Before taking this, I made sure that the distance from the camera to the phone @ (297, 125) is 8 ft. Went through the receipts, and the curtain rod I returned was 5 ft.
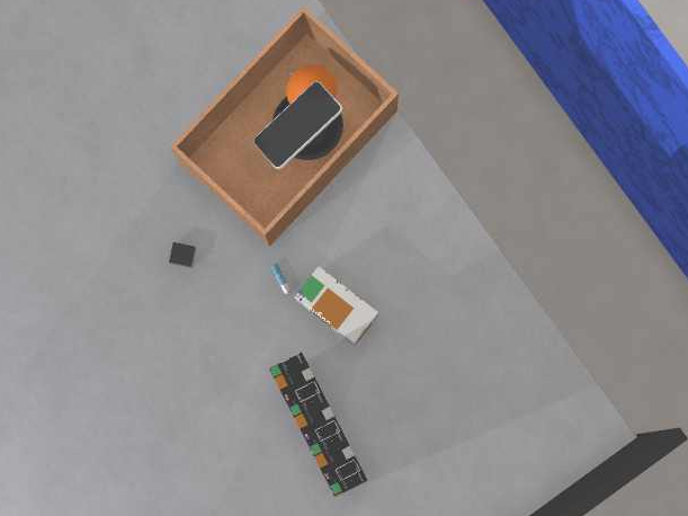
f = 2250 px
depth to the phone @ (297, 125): 8 ft
